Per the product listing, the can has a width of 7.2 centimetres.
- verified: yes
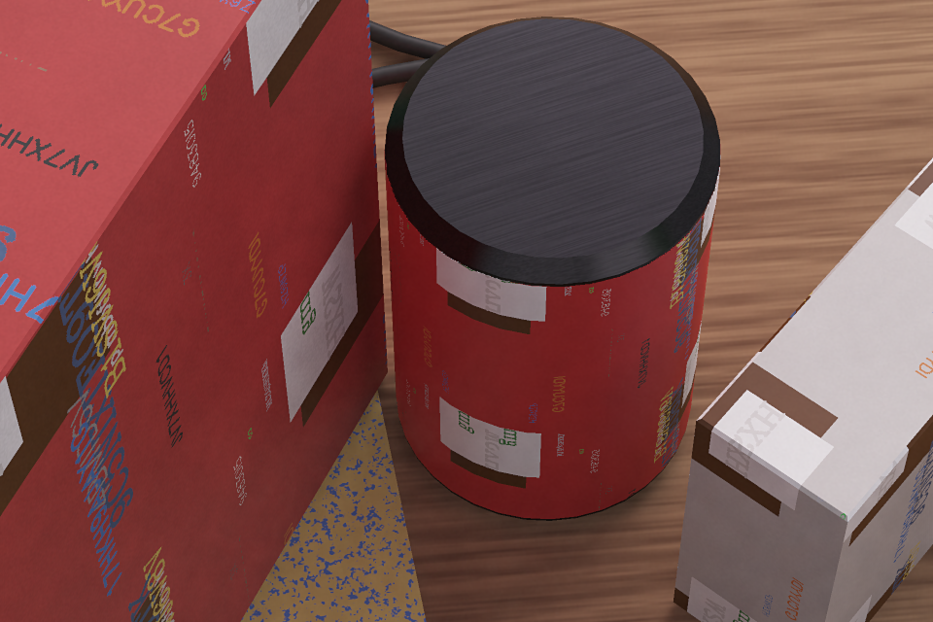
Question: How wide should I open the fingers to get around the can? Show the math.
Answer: Real size ≈ 7.2 cm (as stated)
So the width is 7.2 cm.
